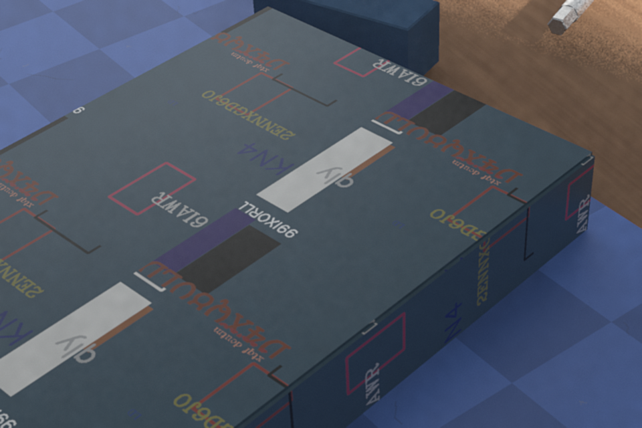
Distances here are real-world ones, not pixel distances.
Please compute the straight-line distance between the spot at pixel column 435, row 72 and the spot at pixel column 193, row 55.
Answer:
9 cm
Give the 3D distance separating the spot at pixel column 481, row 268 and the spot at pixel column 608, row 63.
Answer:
14.5 cm
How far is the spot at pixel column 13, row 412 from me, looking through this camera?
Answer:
29.7 cm
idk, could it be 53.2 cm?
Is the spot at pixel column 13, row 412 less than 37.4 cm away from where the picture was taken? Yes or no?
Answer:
Yes
